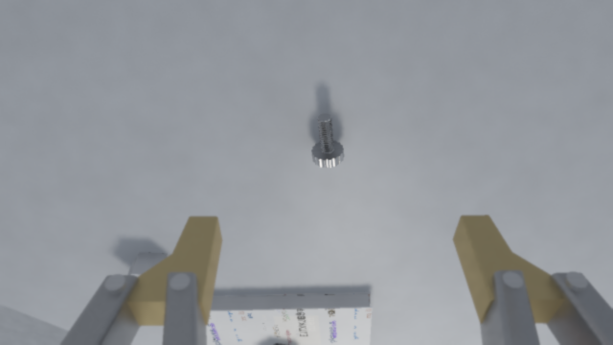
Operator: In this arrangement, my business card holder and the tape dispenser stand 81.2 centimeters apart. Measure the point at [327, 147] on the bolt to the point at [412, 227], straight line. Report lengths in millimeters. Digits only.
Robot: 108
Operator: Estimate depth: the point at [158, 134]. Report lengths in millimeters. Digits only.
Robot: 268
